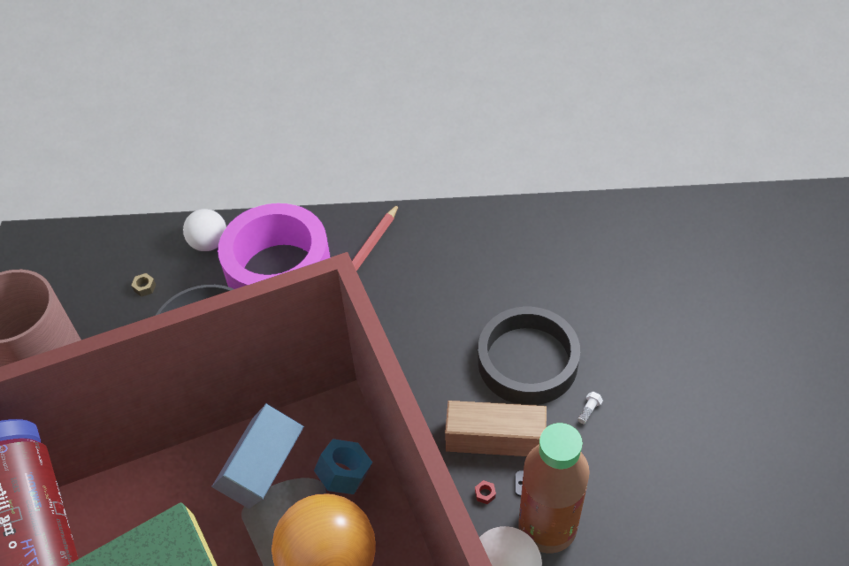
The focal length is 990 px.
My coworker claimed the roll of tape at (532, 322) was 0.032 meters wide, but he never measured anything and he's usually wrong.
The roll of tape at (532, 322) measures 0.091 meters across.
